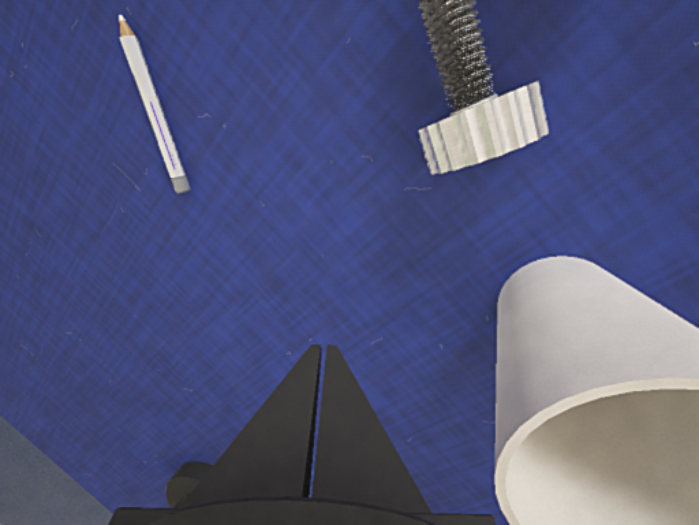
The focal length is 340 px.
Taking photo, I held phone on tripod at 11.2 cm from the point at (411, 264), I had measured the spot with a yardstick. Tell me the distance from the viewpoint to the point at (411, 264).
11.2 cm
